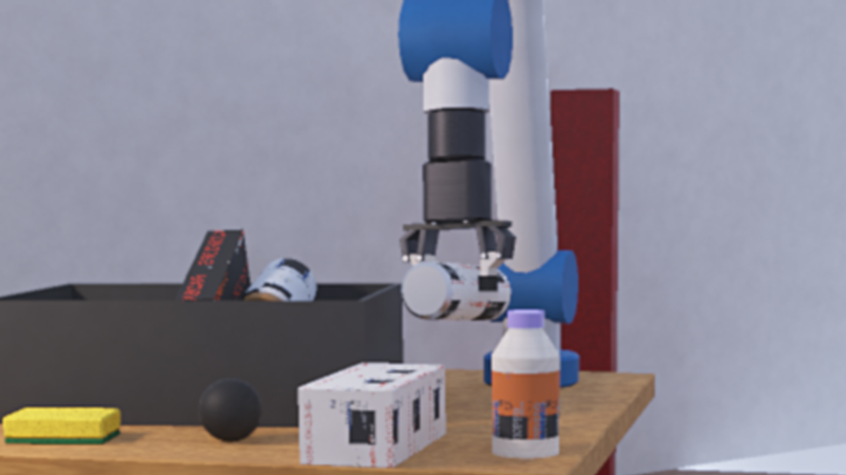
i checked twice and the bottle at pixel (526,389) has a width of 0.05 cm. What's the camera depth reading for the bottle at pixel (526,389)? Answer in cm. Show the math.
0.05 cm can't be right, so I'll go by the picture.
True size ≈ 5.4 cm
Endpoints: (493, 383), (557, 383)
Size in the image = 557 - 493 = 64 px
Focal length ≈ 1570 px
Distance = focal length * true size / size in the image = 1570 * 5.4 / 64 = 132.5 cm
